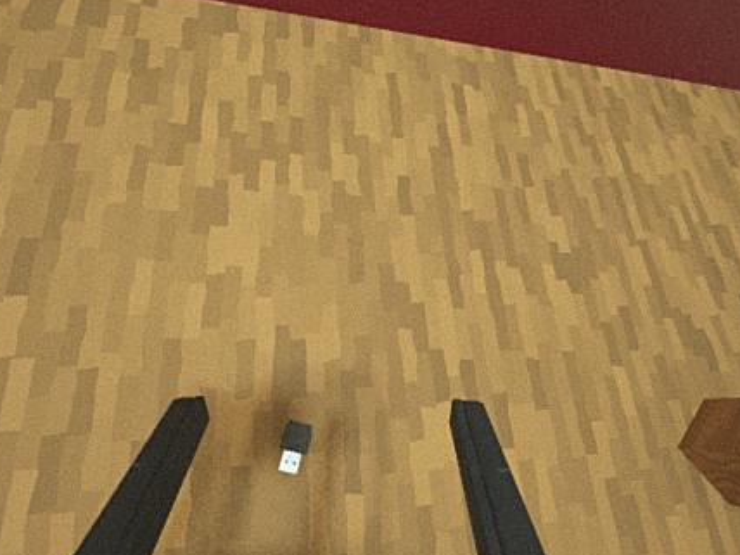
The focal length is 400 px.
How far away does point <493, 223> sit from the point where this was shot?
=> 38.2cm
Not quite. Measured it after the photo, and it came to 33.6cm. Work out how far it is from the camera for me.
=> 33.6cm
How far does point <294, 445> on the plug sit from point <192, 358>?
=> 8.1cm
